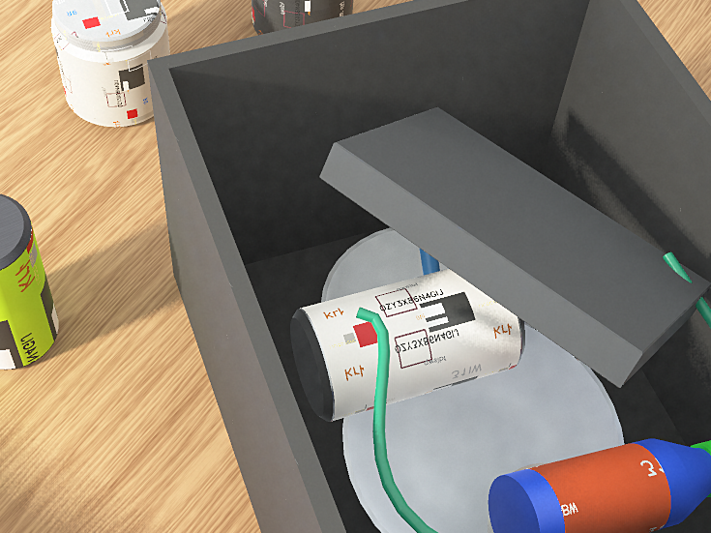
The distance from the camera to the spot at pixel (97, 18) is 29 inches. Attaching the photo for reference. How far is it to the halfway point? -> 14.5 inches
